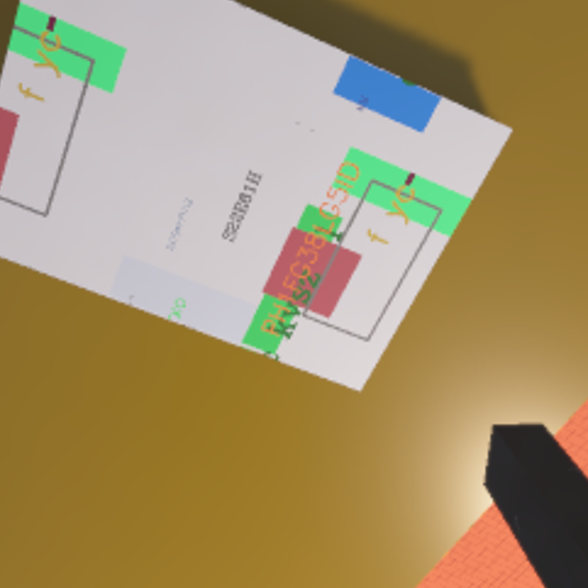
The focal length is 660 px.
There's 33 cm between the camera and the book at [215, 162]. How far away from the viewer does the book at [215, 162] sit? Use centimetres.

33 cm, going by the figure you gave.

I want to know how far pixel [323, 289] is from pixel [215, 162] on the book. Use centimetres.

It comes to 8.9 cm.

